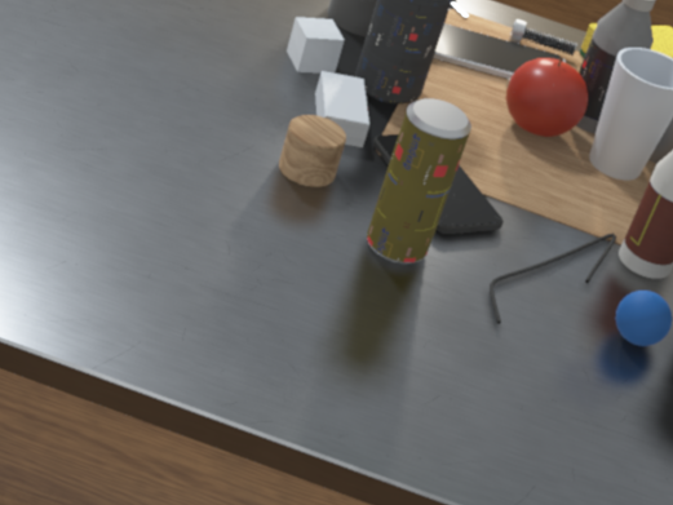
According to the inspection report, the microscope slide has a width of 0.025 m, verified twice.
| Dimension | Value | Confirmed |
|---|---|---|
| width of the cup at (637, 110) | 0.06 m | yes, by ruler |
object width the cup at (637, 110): 0.06 m
